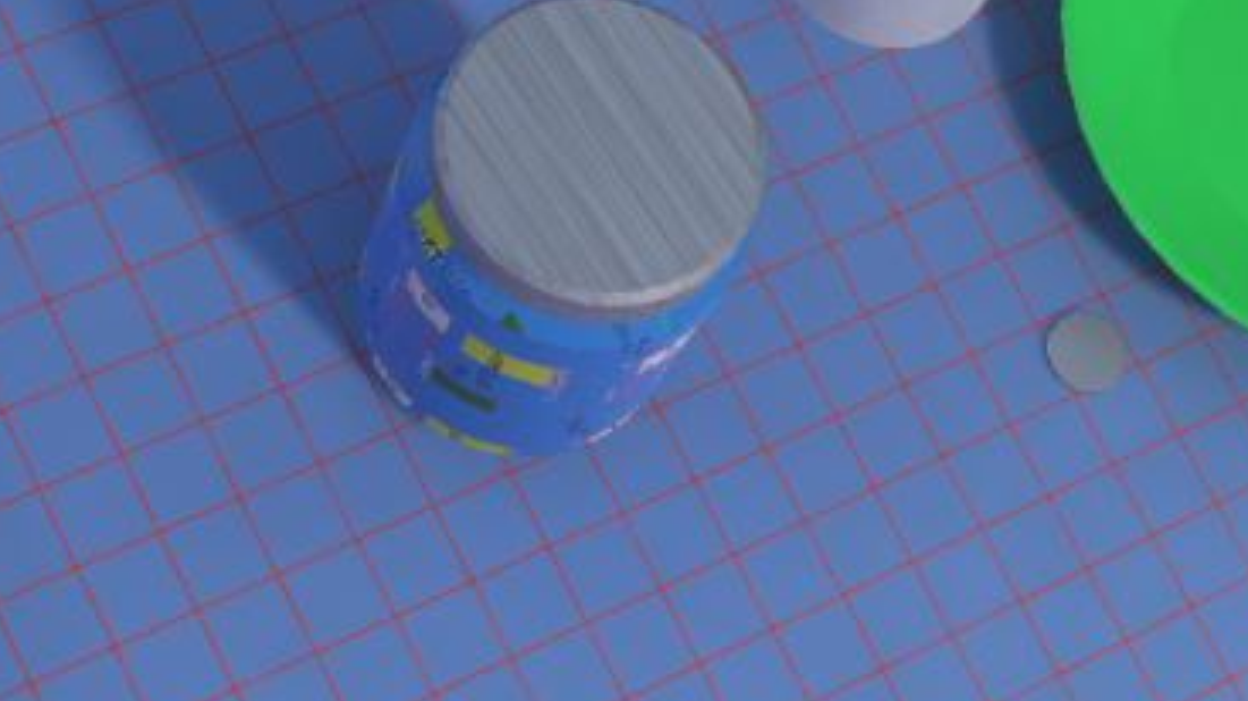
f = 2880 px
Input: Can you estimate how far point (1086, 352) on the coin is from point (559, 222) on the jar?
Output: 17.9 cm
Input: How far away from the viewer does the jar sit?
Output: 56.2 cm
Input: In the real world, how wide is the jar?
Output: 7 cm
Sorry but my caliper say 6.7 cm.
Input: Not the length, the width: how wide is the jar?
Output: 6.7 cm
